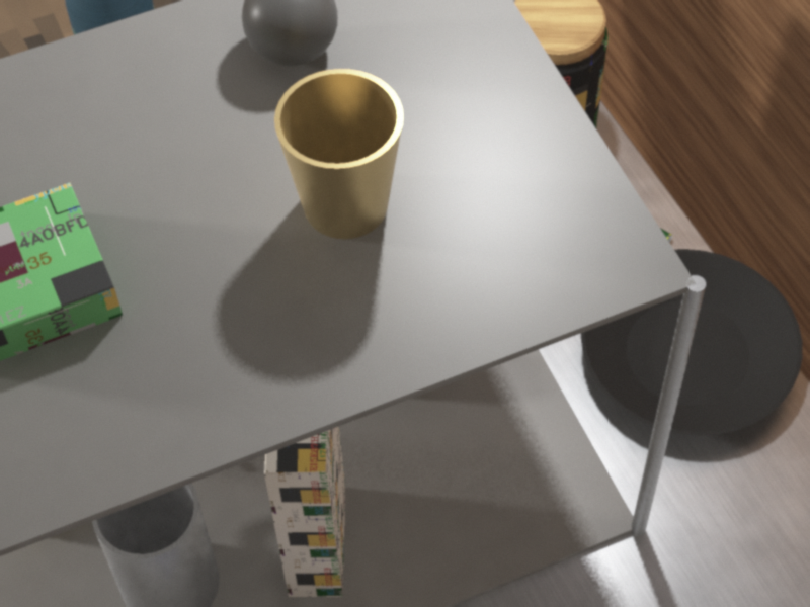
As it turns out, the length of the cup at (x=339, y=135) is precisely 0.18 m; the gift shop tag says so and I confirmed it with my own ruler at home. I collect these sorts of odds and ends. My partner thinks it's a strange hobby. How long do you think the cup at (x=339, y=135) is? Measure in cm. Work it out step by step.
Real size = 18.0 cm, as given
There's nothing to calculate: the length is 18.0 cm.
